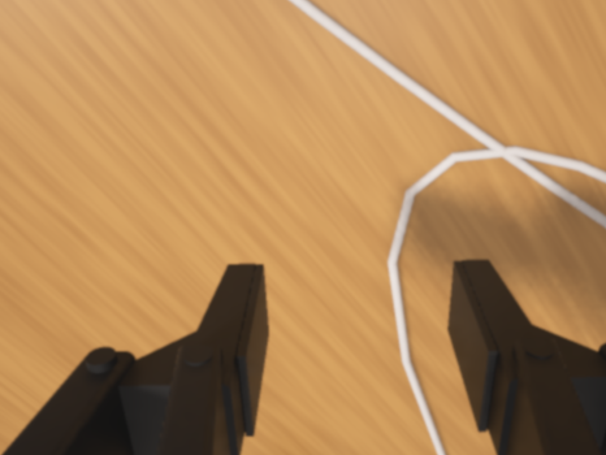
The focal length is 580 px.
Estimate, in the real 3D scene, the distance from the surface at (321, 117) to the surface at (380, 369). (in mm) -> 110 millimetres.
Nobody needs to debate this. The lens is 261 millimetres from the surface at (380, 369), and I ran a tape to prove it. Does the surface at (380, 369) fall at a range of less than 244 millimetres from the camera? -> Nope.
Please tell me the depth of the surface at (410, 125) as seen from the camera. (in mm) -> 207 millimetres.
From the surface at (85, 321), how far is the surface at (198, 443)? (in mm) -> 188 millimetres.
